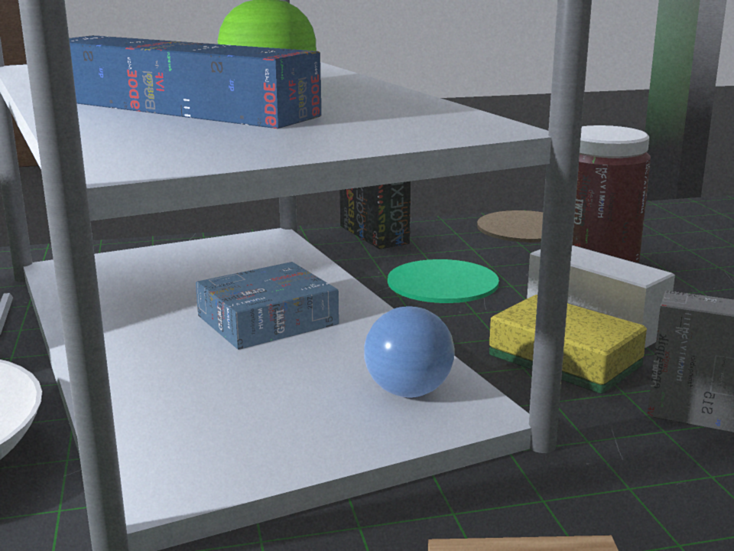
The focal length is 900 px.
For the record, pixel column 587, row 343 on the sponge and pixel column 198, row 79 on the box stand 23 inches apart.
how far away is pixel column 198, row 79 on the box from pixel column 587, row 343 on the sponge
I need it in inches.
23 inches
